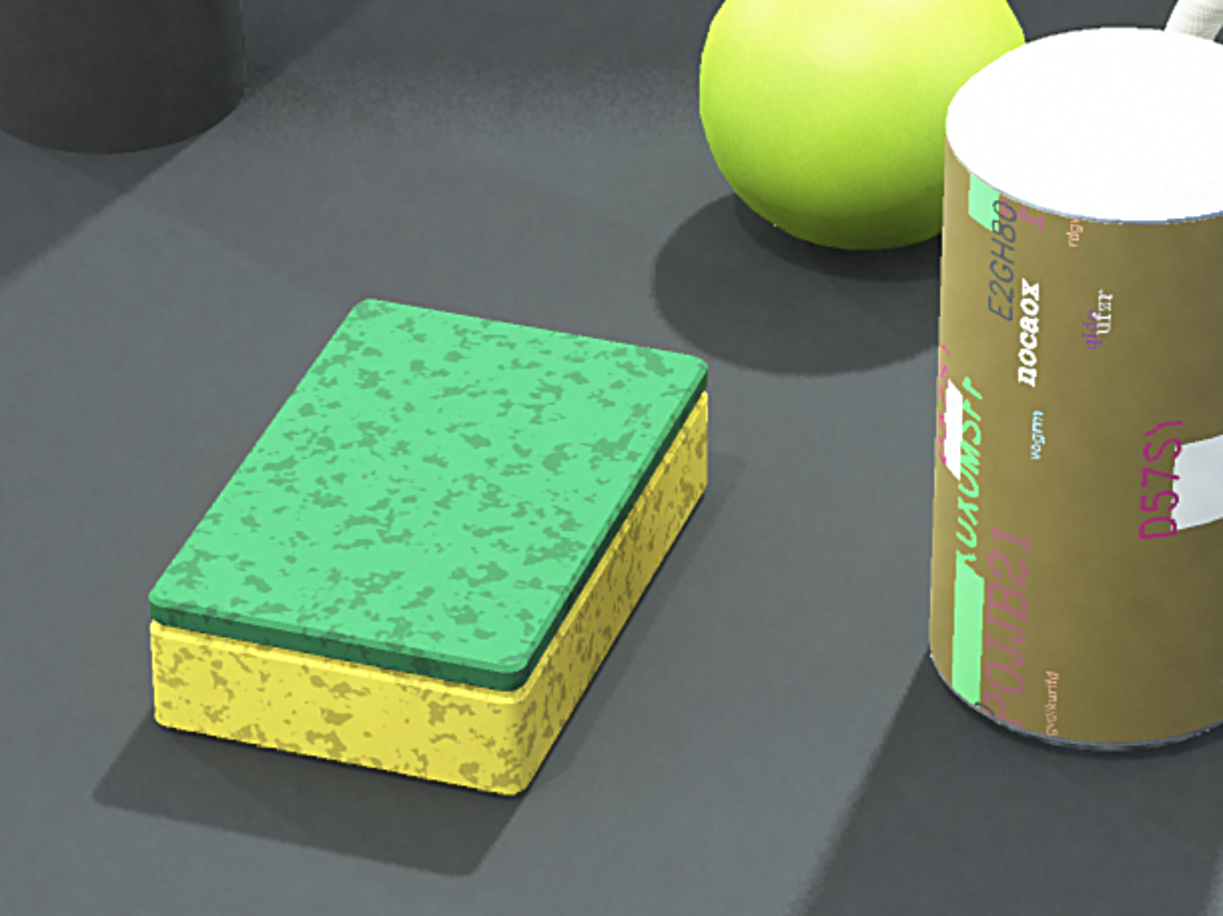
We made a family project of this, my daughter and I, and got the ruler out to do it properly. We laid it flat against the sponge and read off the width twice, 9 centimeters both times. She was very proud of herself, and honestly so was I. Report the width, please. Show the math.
True span = 9.0 cm (your figure)
Answer: 9.0 cm
